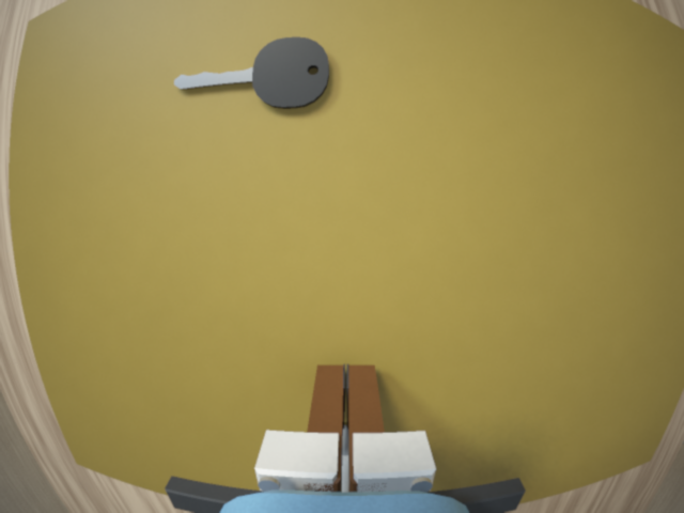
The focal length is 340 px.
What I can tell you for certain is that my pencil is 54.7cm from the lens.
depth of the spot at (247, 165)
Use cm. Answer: 11.8
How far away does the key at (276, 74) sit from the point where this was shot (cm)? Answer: 10.9
